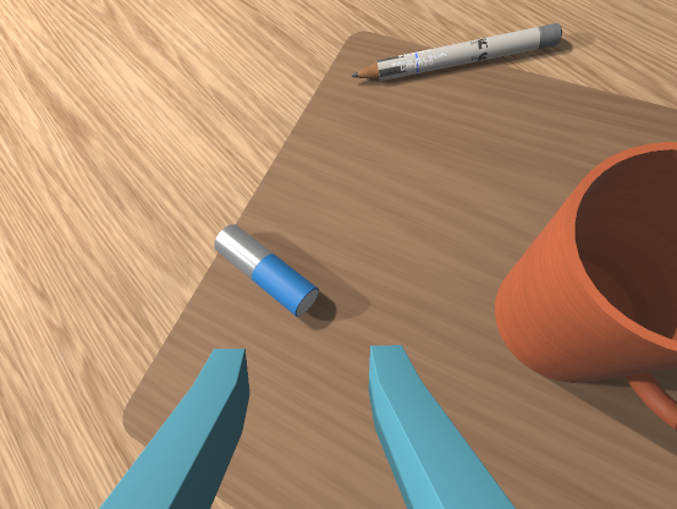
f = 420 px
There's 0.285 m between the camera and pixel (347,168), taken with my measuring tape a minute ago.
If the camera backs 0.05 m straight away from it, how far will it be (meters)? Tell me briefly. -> That would be 0.335 m.
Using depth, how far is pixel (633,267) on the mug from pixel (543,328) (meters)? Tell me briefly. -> Pixel (633,267) on the mug and pixel (543,328) are 0.077 m apart.
